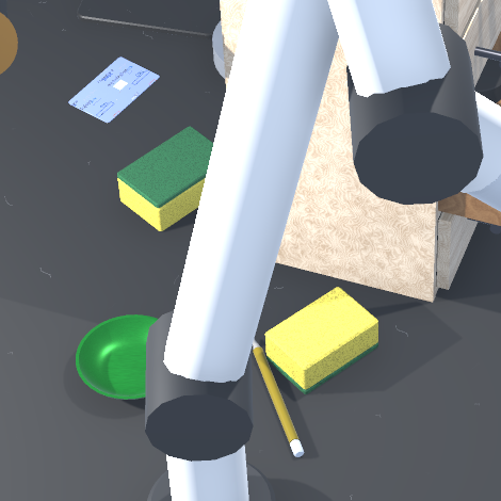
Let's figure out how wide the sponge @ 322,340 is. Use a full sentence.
The sponge @ 322,340 measures 0.07 metres across.
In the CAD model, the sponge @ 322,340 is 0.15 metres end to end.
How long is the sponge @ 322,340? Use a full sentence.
The span of the sponge @ 322,340 along its longest direction is 0.15 metres.
